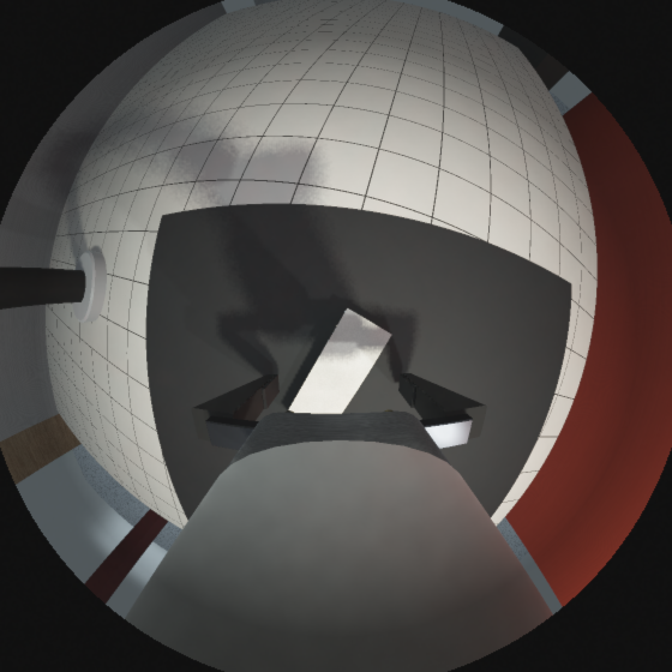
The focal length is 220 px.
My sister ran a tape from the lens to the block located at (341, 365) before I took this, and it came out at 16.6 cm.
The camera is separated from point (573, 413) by 34.7 cm.
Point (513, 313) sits 17.4 cm from the camera.
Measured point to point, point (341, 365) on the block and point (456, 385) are 11.5 cm apart.
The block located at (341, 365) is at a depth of 16.6 cm.
